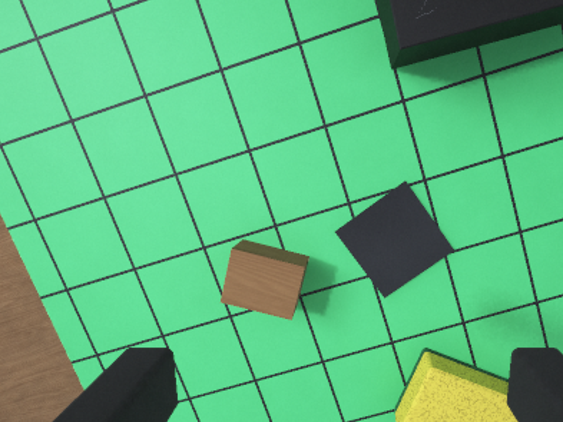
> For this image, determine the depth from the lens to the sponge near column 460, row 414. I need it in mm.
Roughly 293 millimetres.
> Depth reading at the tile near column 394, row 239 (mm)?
Roughly 317 millimetres.
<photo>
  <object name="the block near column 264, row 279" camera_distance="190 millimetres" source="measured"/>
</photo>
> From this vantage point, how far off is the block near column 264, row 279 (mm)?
190 millimetres.
